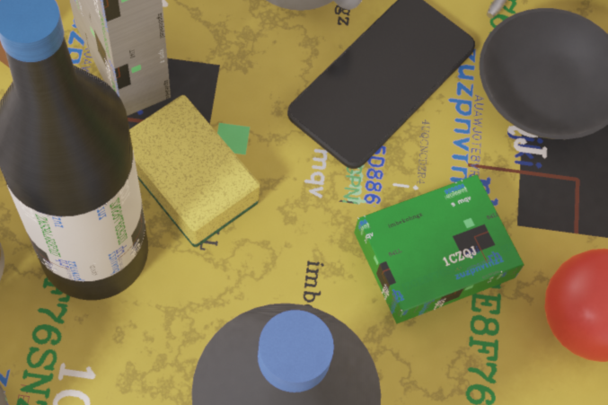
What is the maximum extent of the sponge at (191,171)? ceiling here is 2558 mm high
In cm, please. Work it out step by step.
Distance from the camera ≈ 80.9 cm
Edges: (147, 117), (232, 222)
Apparent size = sqrt((232 - 147)^2 + (222 - 117)^2) = 135 px
Focal length ≈ 1150 px
True size = distance from the camera * apparent size / focal length = 80.9 * 135 / 1150 = 9.5 cm
